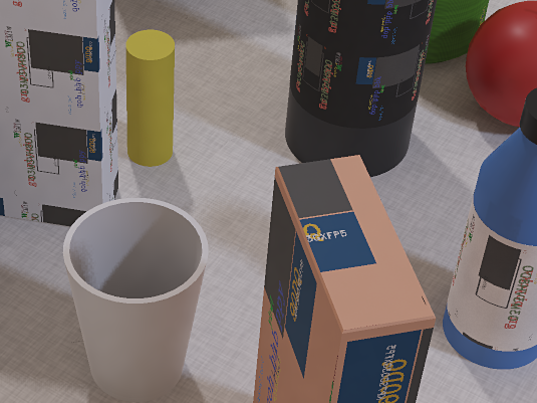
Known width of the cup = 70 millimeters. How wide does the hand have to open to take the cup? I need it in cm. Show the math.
Real size = 7.0 cm (given)
No estimate is needed, so the answer is 7.0 cm.
